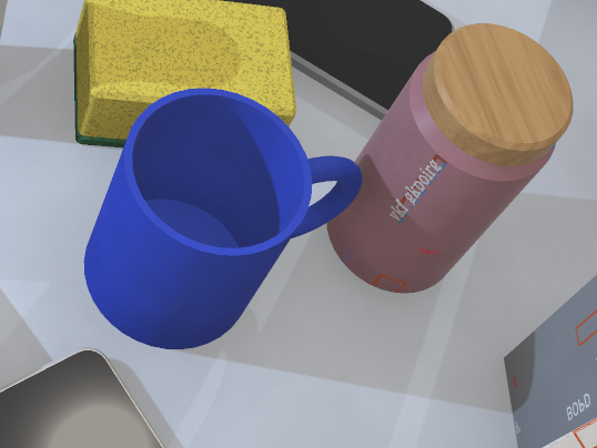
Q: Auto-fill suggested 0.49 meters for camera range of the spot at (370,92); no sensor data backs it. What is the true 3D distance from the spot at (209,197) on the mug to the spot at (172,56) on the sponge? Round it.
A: 0.06 meters
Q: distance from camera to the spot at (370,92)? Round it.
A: 0.63 meters
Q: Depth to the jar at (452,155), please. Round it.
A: 0.5 meters
